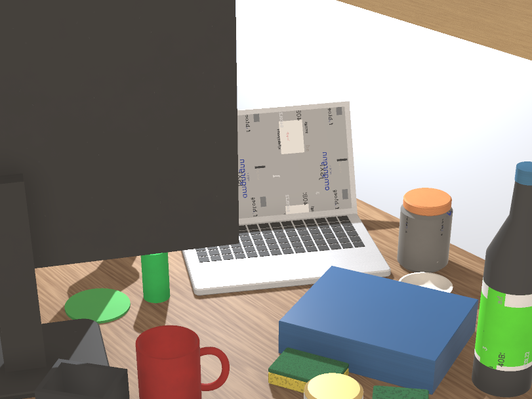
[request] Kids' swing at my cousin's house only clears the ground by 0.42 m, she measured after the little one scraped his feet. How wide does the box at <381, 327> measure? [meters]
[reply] 0.23 m
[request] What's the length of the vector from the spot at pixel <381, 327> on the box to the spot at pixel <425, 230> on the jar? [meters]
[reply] 0.25 m
